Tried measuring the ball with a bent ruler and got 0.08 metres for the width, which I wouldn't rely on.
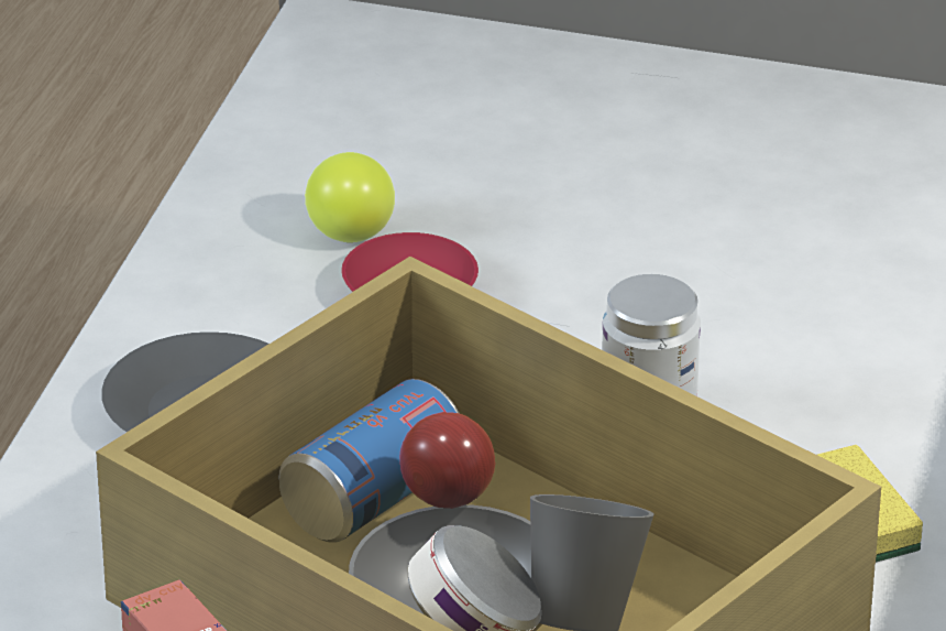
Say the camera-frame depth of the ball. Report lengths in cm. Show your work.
Real size ≈ 6.5 cm
Edge pixels: (305, 197), (394, 197)
Size in pixels = 394 - 305 = 89 px
Focal length ≈ 3890 px
Depth = focal length * real size / size in pixels = 3890 * 6.5 / 89 = 284.1 cm
